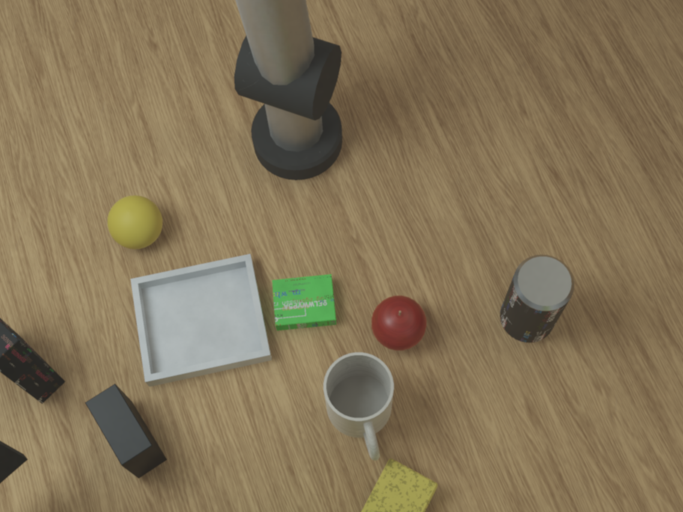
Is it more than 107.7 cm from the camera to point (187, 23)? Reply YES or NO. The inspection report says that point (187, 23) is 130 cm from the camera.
YES

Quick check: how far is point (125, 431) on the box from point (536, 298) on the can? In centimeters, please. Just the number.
46.2

